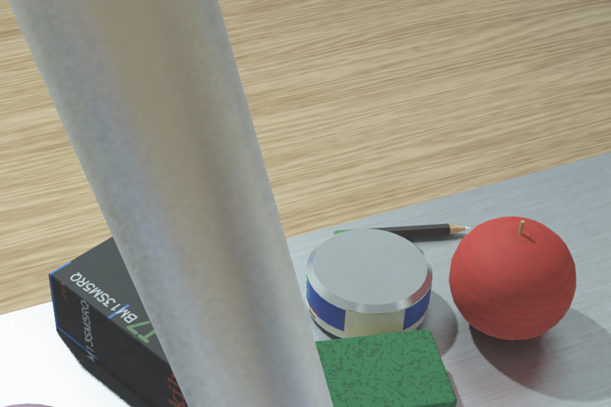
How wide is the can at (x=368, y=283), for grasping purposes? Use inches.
3.3 inches
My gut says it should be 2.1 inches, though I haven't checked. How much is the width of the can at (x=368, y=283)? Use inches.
3.3 inches
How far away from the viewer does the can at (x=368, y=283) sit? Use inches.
30.9 inches
